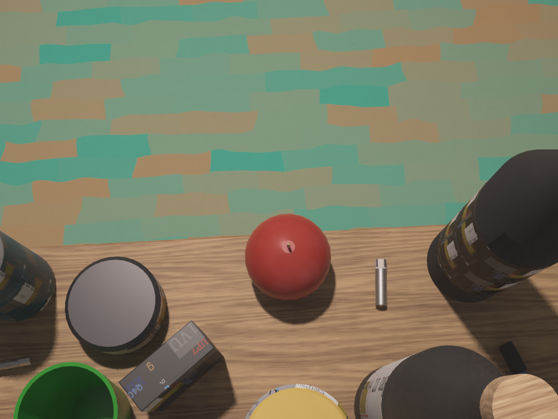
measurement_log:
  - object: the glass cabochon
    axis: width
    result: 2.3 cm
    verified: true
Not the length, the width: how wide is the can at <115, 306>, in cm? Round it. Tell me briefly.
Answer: Somewhere near 9 cm.
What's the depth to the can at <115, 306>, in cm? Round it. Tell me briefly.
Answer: Roughly 54 cm.
